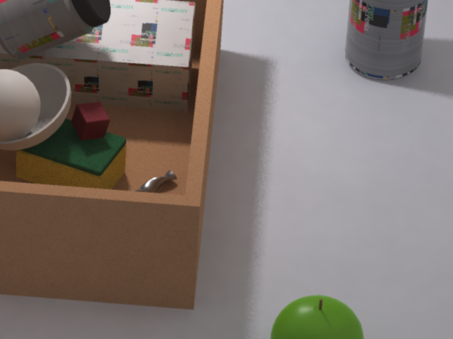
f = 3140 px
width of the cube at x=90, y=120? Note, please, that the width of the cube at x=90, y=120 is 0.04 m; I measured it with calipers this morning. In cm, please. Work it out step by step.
Actual size: about 4.0 cm (given)
No estimate is needed, so the answer is 4.0 cm.
